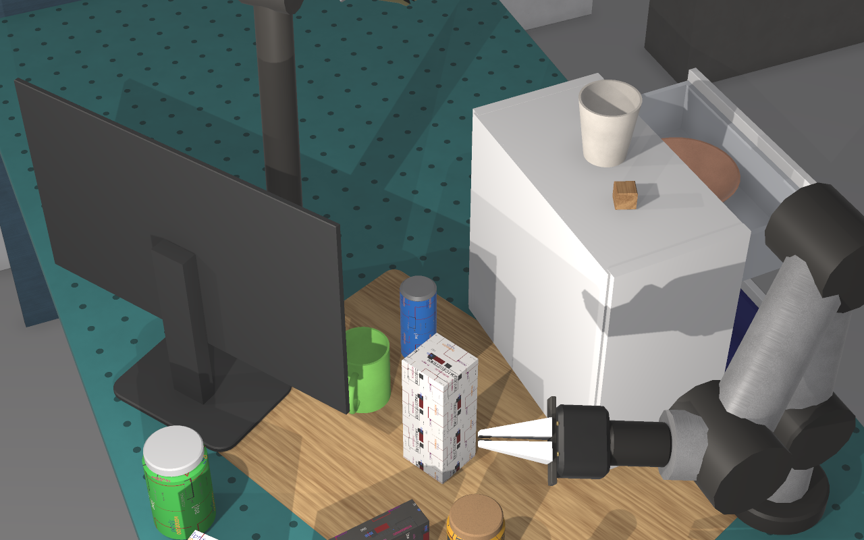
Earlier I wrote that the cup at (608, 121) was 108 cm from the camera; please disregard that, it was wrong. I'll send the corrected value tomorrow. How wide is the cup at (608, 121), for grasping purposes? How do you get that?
Depth ≈ 194.4 cm
Opposite edges: (580, 123), (635, 123)
Size in pixels = 635 - 580 = 55 px
Focal length ≈ 1520 px
Physical size = depth × size in pixels / focal length = 194.4 × 55 / 1520 = 7.0 cm
